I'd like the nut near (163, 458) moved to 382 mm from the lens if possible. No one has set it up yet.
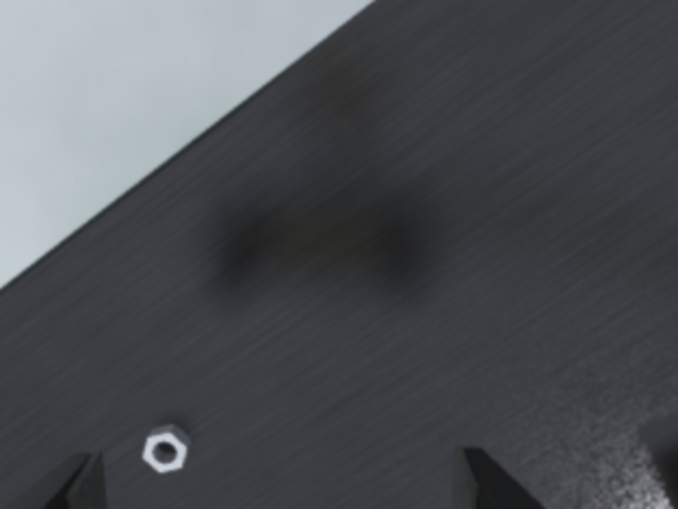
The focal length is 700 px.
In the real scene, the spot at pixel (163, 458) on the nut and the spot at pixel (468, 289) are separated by 115 mm, point to point.
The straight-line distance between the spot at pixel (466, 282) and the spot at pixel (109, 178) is 988 mm.
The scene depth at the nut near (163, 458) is 231 mm.
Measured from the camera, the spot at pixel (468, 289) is 221 mm away.
